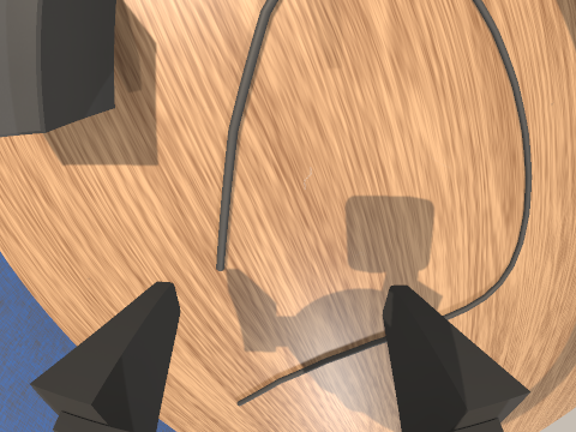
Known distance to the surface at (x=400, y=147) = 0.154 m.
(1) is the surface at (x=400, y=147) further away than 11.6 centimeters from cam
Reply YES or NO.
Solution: YES
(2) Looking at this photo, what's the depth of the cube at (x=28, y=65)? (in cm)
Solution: ~7 centimeters
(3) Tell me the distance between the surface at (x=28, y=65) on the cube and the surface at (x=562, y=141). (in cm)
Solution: ~29.1 centimeters
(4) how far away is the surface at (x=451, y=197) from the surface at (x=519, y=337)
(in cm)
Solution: ~21.2 centimeters
